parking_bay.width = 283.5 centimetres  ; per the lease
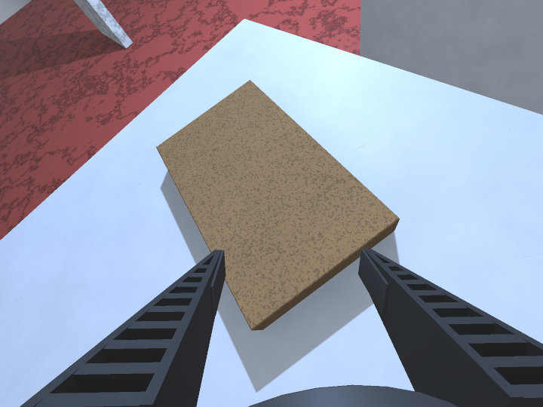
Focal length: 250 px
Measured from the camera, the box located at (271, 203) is 21.4 centimetres away.
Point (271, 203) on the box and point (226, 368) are 13.4 centimetres apart.
